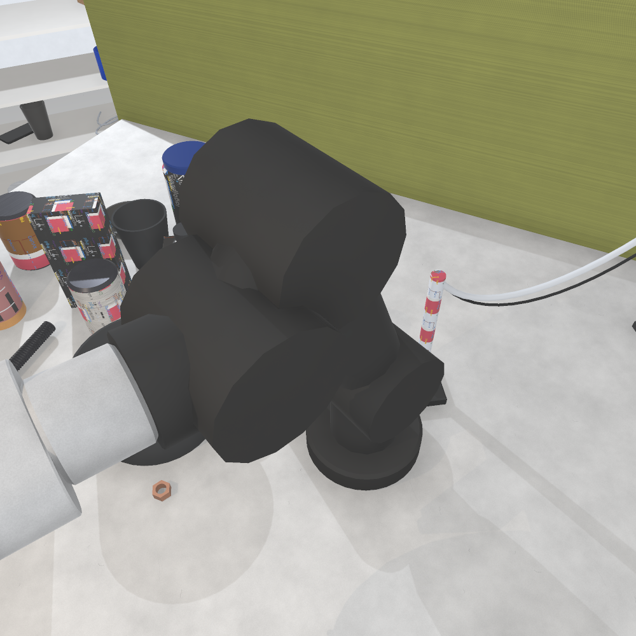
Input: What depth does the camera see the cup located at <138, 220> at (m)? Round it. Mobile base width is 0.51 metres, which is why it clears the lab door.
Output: 0.91 metres.
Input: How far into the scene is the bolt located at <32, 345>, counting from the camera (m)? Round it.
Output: 0.78 metres.
